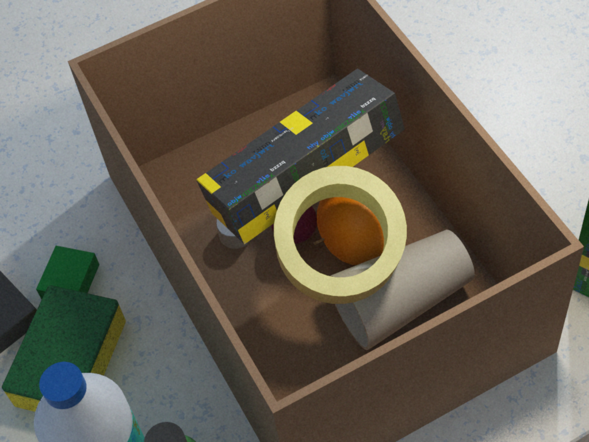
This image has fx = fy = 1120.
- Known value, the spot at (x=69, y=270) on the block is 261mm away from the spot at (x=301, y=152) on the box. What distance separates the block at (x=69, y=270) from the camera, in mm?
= 1024
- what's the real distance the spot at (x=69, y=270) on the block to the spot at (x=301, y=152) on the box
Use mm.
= 261
